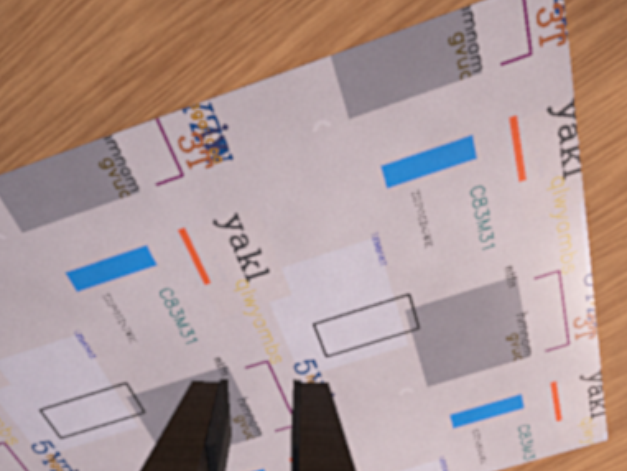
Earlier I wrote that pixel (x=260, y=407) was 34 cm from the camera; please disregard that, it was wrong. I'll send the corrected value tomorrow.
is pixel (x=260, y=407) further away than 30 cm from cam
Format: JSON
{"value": false}

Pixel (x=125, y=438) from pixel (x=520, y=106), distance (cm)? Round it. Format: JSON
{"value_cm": 21}

